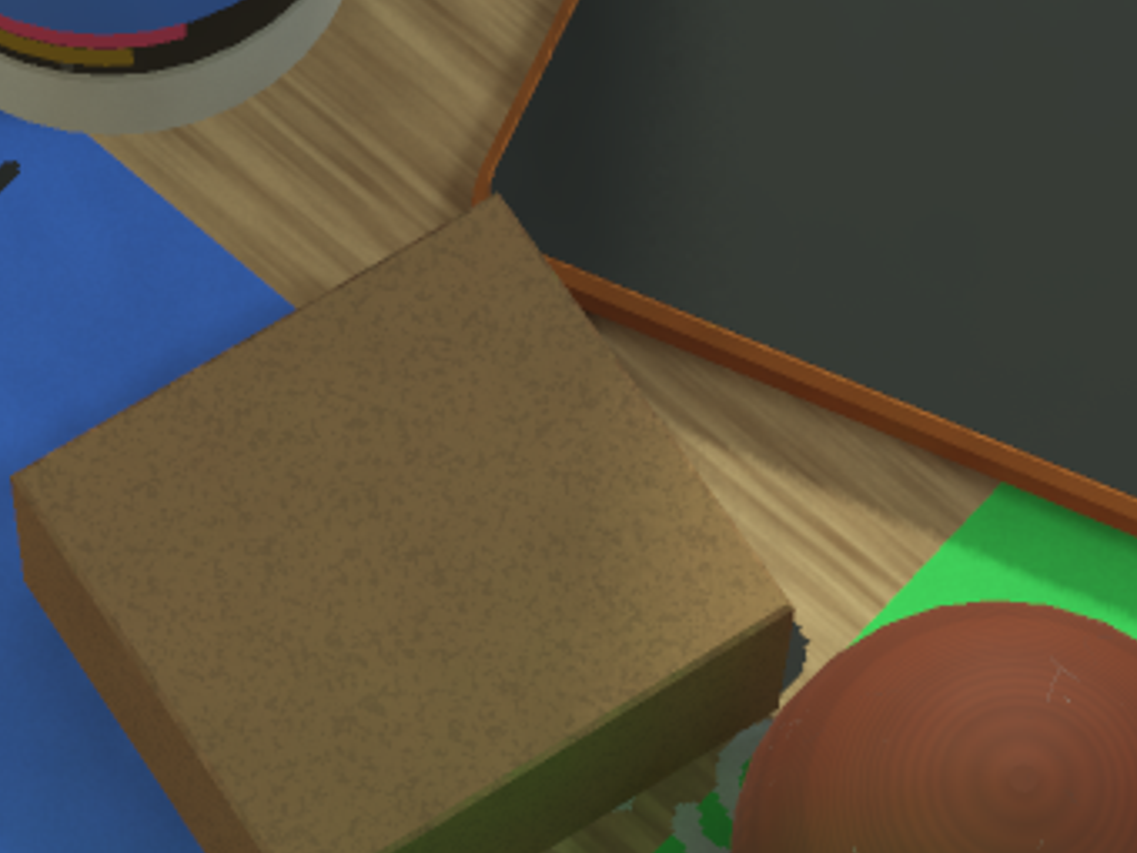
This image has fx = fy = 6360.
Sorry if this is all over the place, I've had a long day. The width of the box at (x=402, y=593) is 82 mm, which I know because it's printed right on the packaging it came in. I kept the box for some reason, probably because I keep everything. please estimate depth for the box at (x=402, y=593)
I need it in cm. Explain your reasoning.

Actual size ≈ 8.2 cm (given)
Edges: (138, 748), (664, 428)
Size in the image = √((664 − 138)² + (748 − 428)²) = 616 px
Depth = focal length × actual size / size in the image = 6360 × 8.2 / 616 = 84.7 cm
